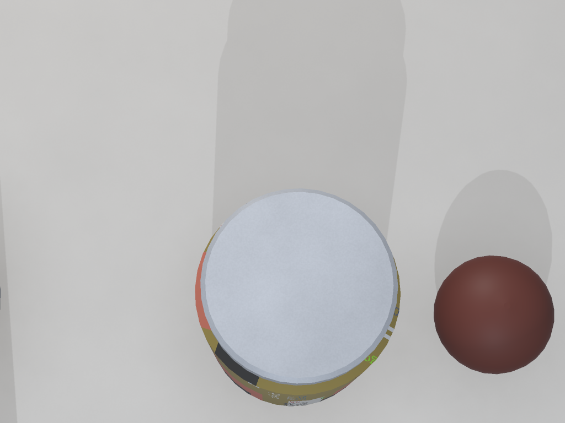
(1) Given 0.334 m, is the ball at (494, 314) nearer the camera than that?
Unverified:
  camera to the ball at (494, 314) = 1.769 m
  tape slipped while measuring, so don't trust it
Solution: no
